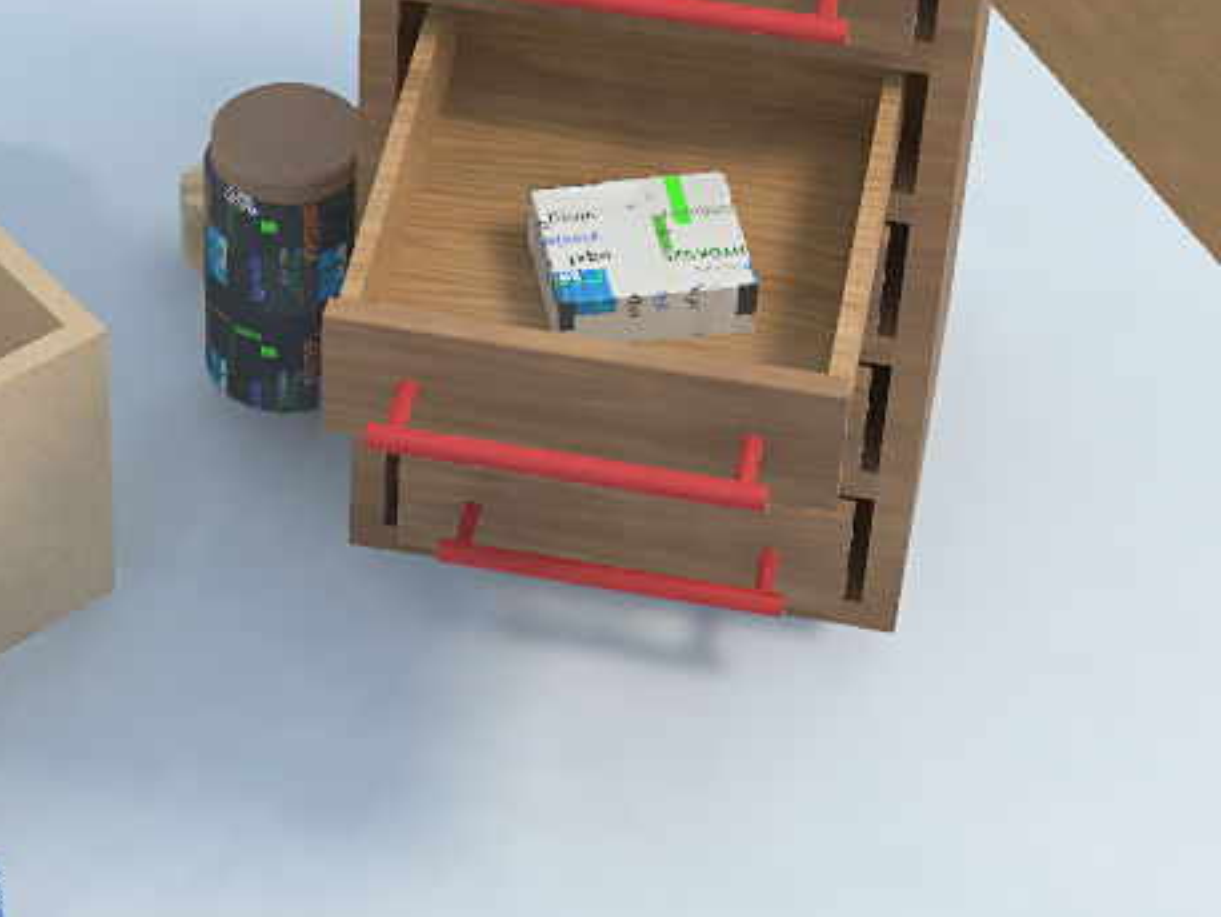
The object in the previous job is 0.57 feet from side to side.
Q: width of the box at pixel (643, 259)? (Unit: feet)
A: 0.3
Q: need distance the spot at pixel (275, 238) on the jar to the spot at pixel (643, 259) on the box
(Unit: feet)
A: 1
